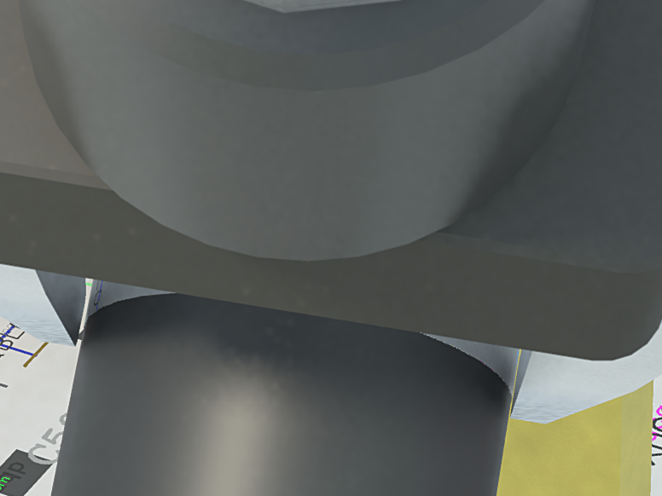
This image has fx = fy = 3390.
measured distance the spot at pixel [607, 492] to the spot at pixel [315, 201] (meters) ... 1.459
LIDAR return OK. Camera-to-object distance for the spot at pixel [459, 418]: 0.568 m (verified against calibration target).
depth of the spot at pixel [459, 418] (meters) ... 0.568
